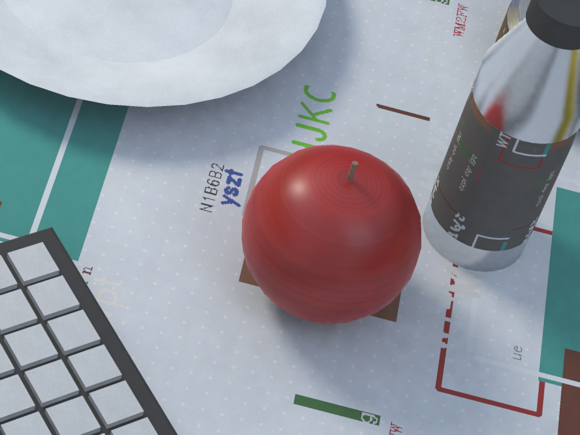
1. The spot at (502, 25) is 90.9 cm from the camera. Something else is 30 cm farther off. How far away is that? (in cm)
It works out to 120.9 cm.
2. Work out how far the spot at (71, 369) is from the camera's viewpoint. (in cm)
That's 73.1 cm.
